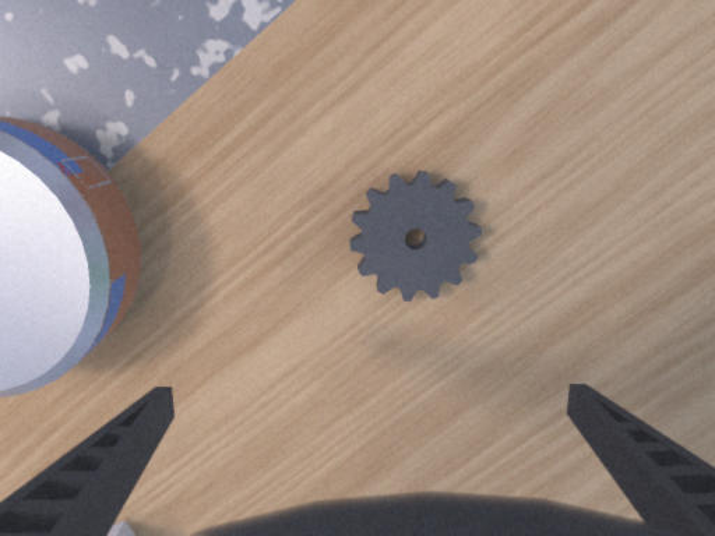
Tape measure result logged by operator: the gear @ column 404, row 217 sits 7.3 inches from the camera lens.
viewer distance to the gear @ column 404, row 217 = 7.3 inches.
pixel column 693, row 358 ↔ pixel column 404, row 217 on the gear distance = 4.9 inches.
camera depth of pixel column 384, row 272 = 7.5 inches.
